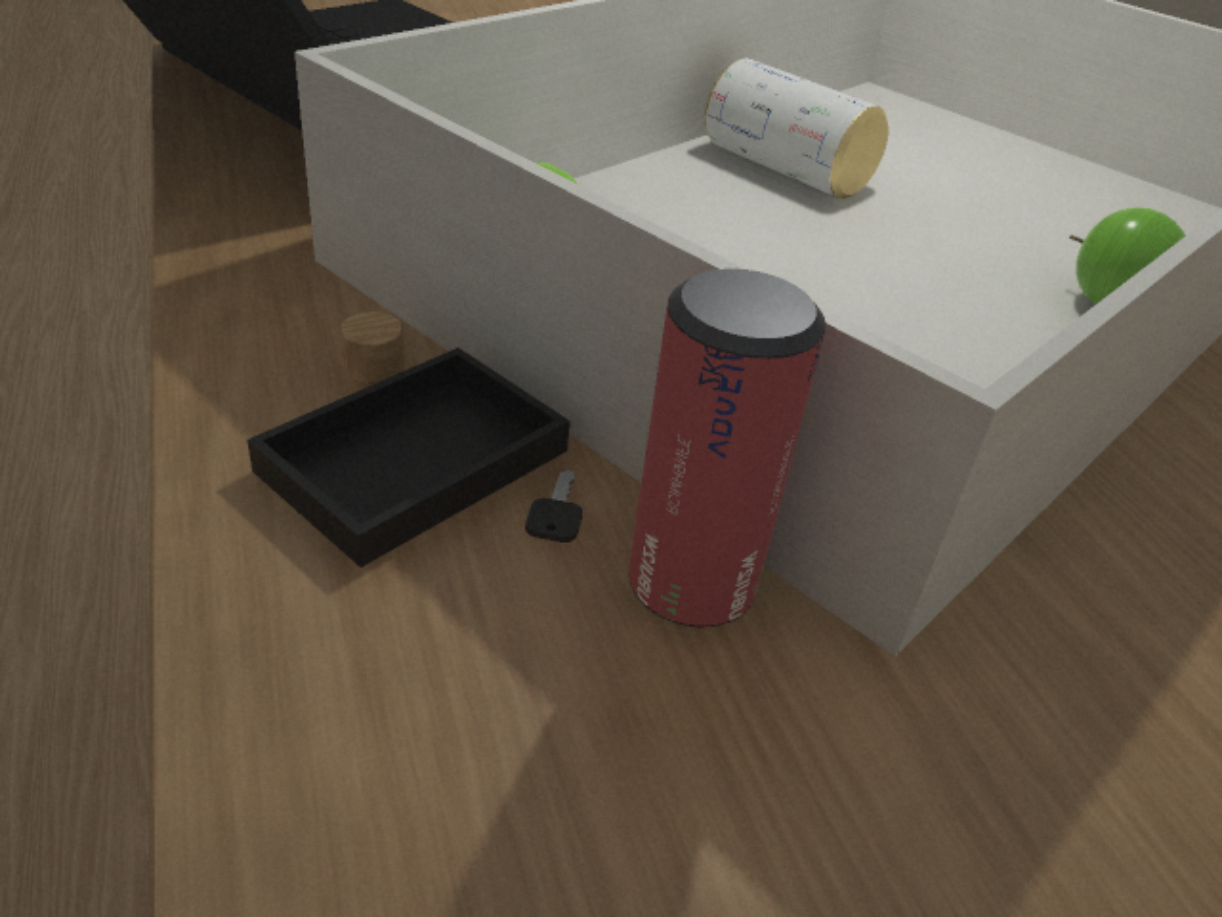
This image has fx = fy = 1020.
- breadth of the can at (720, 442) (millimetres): 51
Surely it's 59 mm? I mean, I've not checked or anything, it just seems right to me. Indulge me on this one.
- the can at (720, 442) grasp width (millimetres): 51
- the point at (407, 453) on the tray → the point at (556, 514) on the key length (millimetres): 78
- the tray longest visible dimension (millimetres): 120
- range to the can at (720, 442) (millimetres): 340
